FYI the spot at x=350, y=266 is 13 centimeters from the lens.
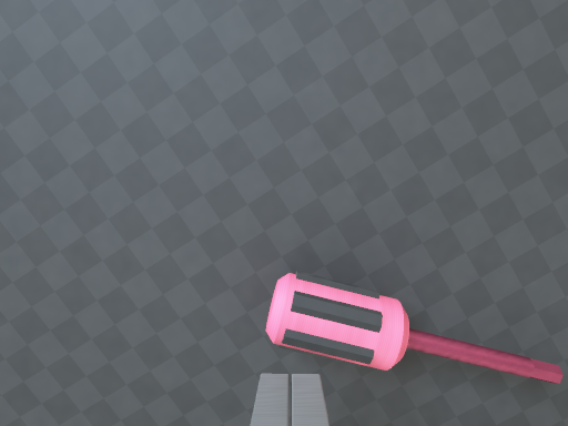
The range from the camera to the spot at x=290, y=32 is 11.7 centimeters.
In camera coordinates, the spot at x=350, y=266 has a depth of 13 centimeters.
